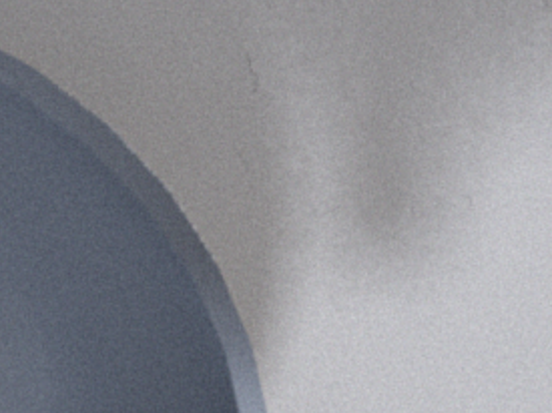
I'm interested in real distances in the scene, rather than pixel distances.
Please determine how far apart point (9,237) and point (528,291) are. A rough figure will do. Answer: 3 inches
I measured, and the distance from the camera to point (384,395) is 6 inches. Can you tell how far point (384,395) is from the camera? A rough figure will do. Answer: 6 inches
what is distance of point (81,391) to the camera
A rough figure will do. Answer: 6 inches
